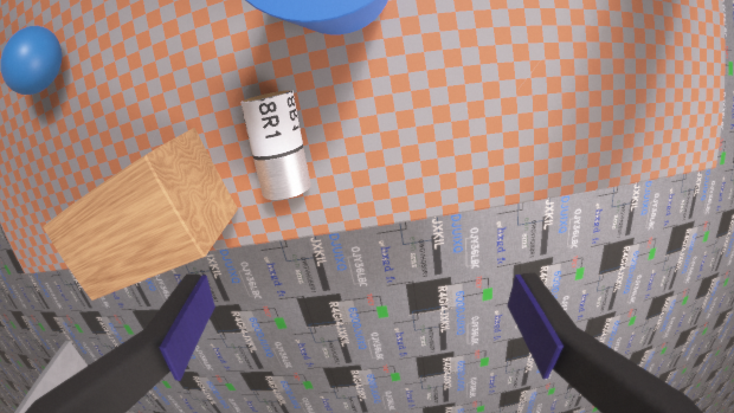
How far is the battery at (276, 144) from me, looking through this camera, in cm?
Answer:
Around 16.3 centimetres.
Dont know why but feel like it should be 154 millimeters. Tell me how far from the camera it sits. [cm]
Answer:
Roughly 16.3 centimetres from the viewpoint.
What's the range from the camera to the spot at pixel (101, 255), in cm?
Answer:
Maybe 15.6 centimetres.
